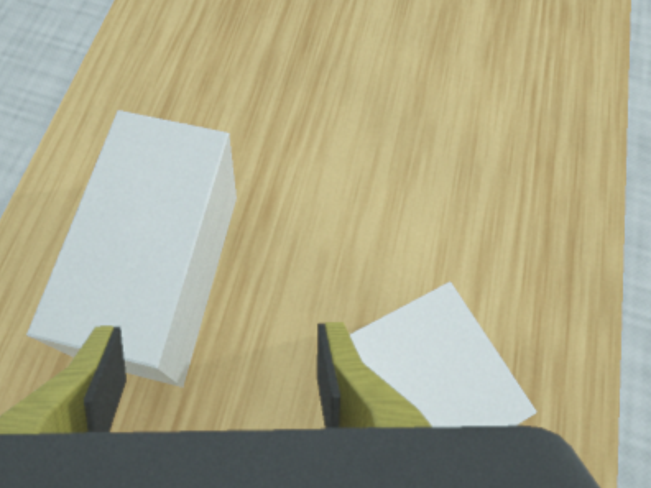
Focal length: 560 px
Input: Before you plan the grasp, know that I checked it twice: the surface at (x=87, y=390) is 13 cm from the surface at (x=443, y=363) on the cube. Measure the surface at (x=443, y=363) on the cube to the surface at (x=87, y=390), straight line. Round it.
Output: 13 cm
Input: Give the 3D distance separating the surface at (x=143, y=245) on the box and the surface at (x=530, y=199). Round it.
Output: ~20 cm
